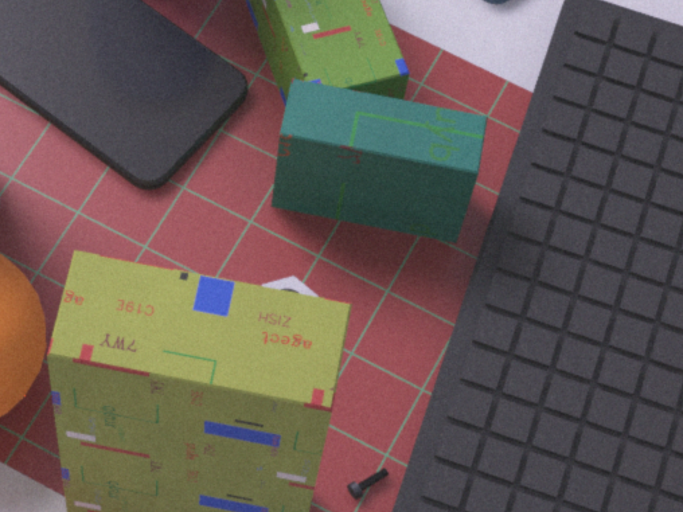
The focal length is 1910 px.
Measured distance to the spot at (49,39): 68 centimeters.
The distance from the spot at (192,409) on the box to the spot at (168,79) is 21 centimeters.
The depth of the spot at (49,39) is 68 centimeters.
